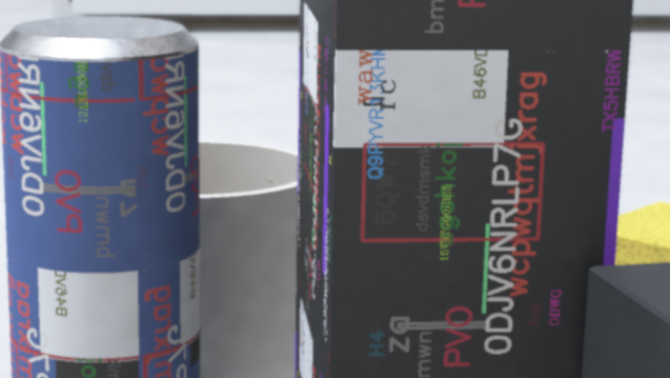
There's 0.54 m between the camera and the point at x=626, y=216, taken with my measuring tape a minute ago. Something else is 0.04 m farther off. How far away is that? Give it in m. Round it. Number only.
0.58
